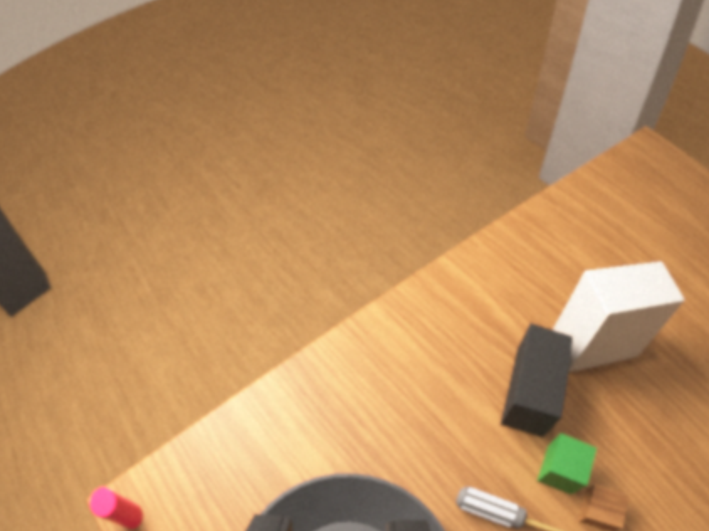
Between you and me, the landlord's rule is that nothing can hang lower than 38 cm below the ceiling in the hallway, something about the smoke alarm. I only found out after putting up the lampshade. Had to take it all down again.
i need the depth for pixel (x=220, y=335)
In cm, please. Around 123.2 cm
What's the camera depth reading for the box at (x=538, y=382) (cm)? Around 33.3 cm
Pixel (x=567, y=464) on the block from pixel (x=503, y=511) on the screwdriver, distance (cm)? Around 6 cm
